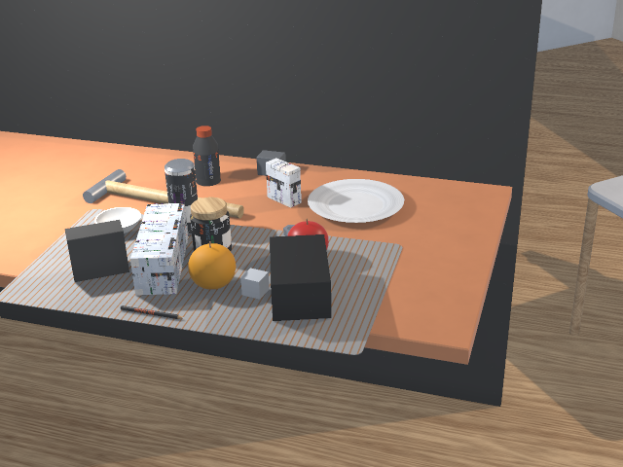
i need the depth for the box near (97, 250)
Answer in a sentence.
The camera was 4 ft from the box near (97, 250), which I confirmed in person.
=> Measured from the camera, the box near (97, 250) is 4 ft away.
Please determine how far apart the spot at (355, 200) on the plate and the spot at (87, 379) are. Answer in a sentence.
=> The vector from the spot at (355, 200) on the plate to the spot at (87, 379) has a length of 3 ft.
